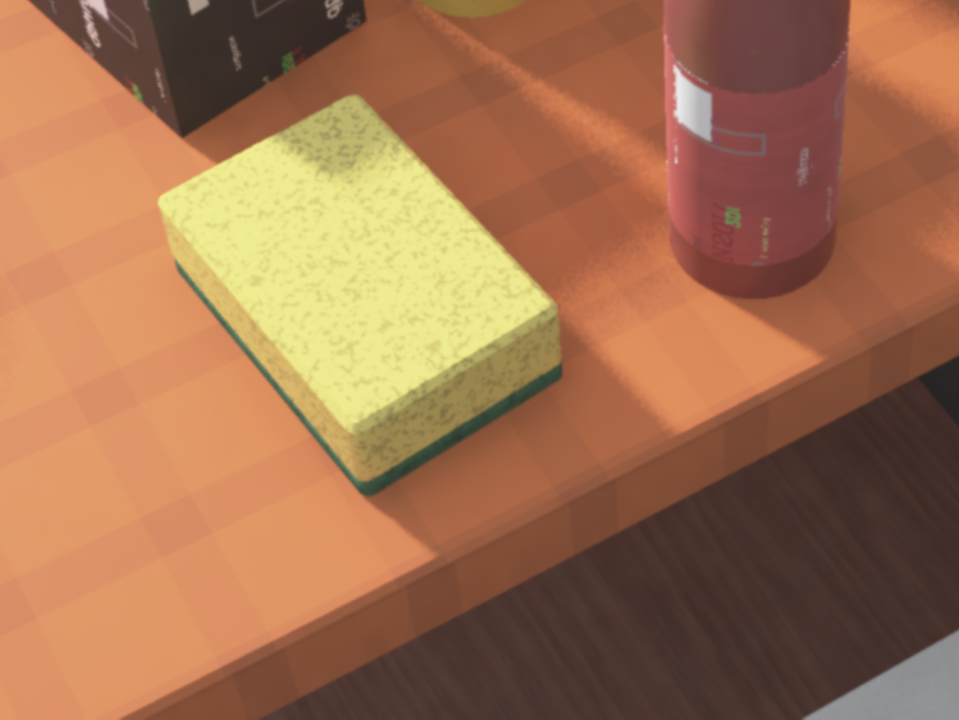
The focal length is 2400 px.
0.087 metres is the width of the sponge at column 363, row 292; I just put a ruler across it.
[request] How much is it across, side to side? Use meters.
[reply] 0.087
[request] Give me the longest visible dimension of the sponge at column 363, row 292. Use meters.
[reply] 0.128
